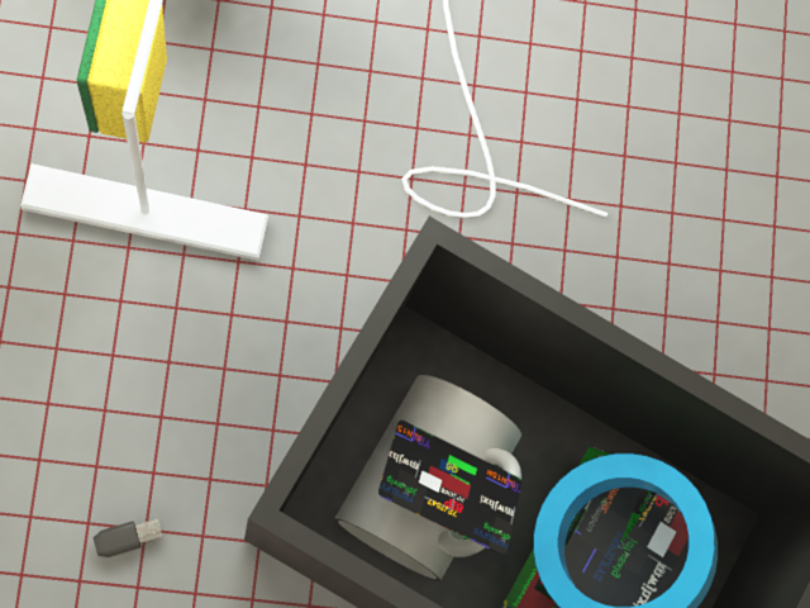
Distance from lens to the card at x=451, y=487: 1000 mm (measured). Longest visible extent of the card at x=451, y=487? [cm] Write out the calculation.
Distance from the camera = 100.0 cm (from the question)
Edges: (388, 456), (513, 518)
Size in pixels = √((513 − 388)² + (518 − 456)²) = 140 px
Focal length ≈ 1600 px
True size = distance from the camera × size in pixels ÷ focal length = 100.0 × 140 ÷ 1600 = 8.8 cm
